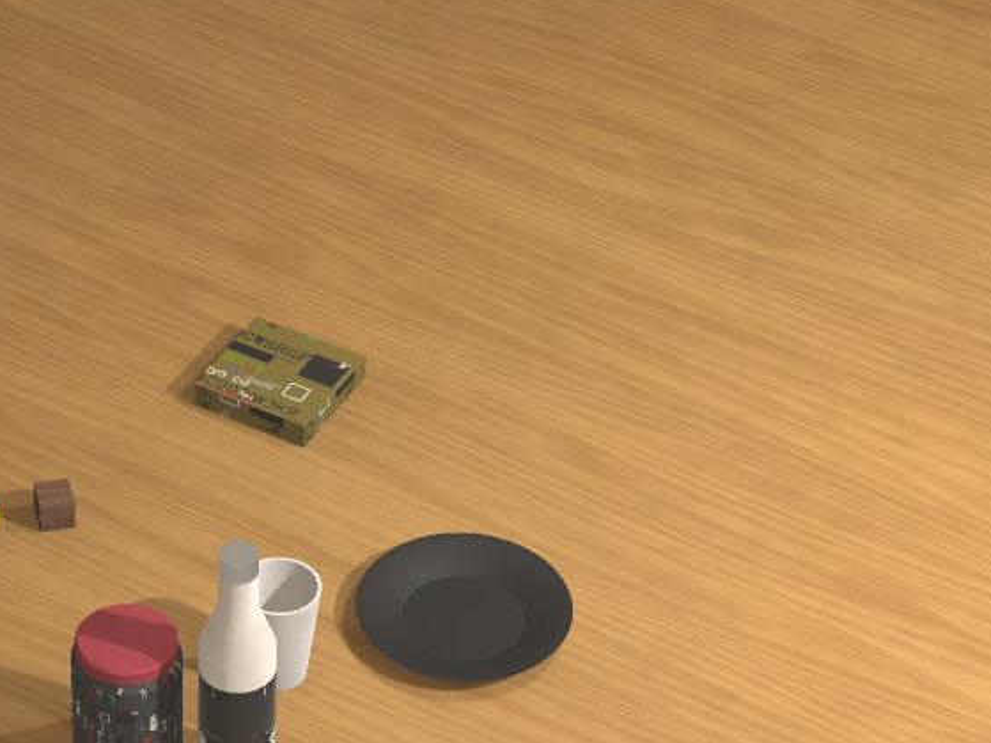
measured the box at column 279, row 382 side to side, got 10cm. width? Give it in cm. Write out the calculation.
Real size ≈ 10.0 cm (your figure)
So the width is 10.0 cm.
